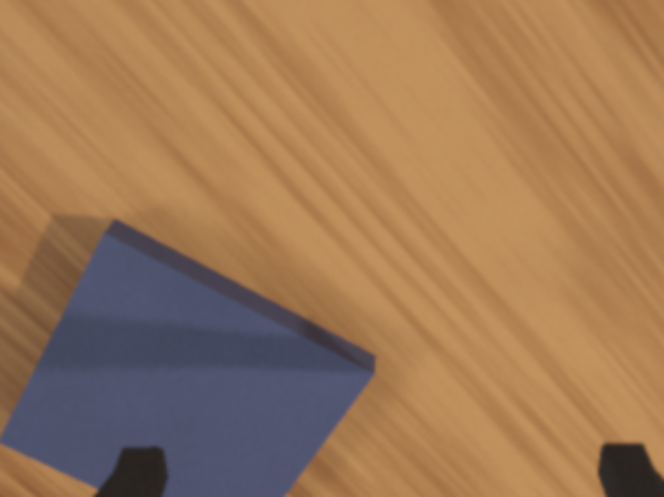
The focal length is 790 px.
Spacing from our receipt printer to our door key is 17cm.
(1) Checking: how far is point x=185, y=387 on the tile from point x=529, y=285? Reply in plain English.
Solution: About 7.6cm, straight-line.
